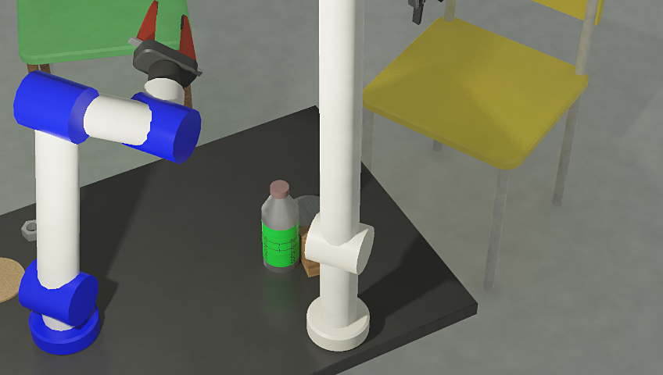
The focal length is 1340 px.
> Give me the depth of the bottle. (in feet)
7 feet
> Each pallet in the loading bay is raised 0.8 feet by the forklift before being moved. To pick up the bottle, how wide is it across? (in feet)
0.2 feet
